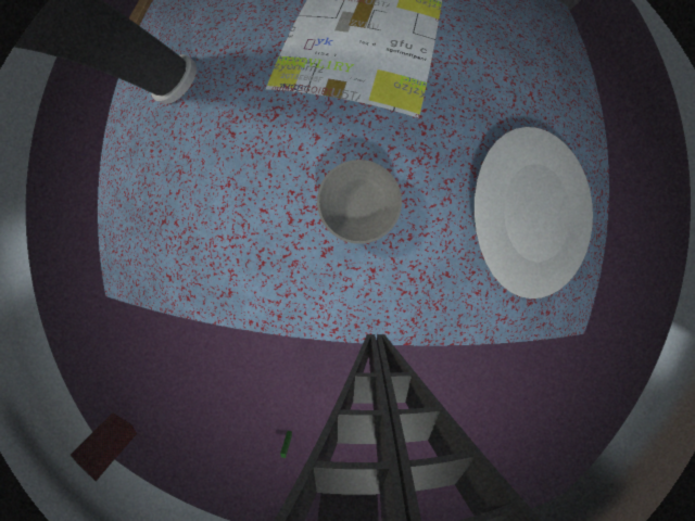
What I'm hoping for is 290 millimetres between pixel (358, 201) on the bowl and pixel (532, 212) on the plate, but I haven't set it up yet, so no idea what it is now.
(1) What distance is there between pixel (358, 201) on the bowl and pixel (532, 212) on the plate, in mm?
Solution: That's roughly 253 millimetres.
